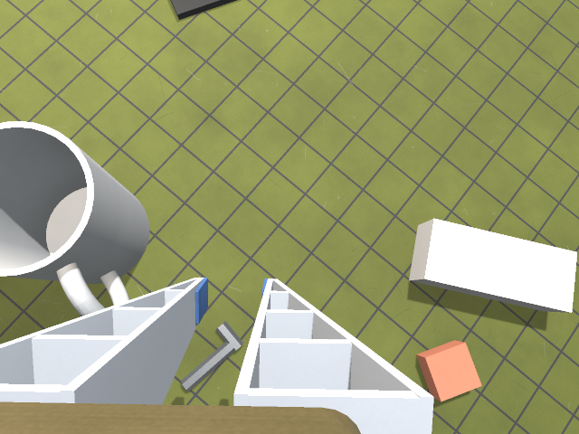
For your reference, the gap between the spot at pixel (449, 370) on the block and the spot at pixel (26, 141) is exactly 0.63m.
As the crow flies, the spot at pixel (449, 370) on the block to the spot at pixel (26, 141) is 0.63m.
